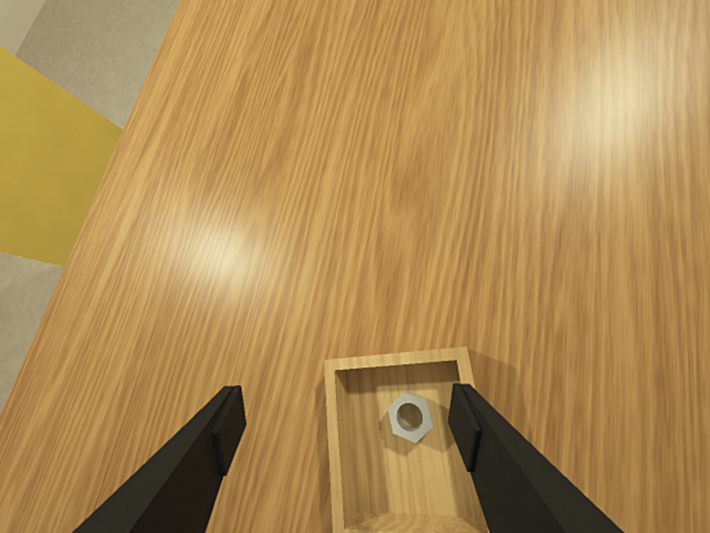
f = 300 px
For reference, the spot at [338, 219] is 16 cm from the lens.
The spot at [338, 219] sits 16 cm from the camera.
